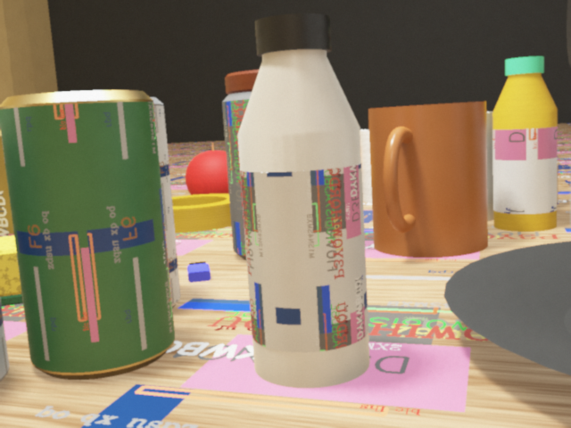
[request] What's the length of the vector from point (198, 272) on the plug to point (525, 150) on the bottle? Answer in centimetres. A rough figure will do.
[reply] Roughly 28 cm.
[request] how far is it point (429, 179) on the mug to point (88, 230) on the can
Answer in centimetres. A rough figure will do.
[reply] Roughly 26 cm.
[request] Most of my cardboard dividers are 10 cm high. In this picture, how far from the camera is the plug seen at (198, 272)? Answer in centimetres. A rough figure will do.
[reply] Roughly 42 cm.
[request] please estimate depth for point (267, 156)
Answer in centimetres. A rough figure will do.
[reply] Roughly 24 cm.
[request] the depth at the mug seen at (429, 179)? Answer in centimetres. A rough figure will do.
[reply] Roughly 44 cm.
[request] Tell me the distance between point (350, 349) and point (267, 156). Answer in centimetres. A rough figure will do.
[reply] Roughly 8 cm.
